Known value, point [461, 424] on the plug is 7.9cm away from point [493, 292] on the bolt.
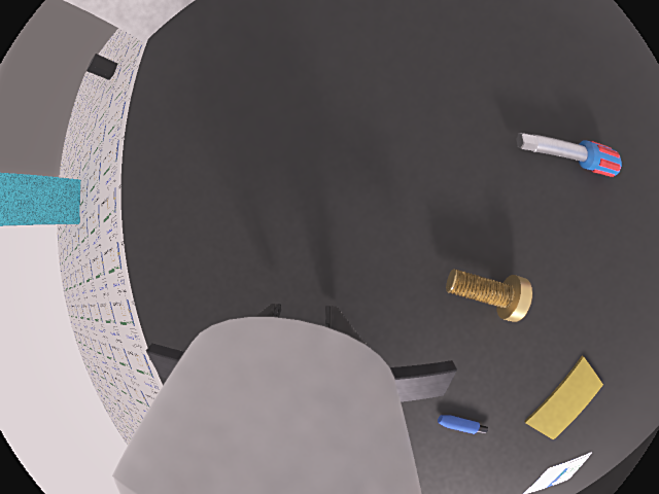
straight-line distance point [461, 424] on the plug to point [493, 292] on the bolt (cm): 7.9
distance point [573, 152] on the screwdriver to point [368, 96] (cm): 10.8
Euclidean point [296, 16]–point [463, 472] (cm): 34
